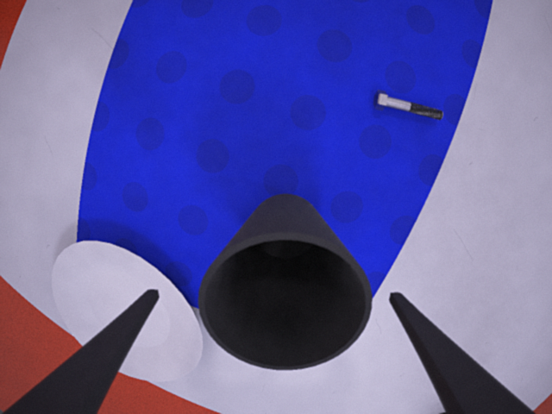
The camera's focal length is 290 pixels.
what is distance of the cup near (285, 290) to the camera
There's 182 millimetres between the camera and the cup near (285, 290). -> 182 millimetres
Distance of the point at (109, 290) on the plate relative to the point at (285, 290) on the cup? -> Roughly 177 millimetres
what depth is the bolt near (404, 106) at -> Roughly 175 millimetres
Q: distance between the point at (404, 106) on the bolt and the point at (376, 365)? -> Roughly 252 millimetres
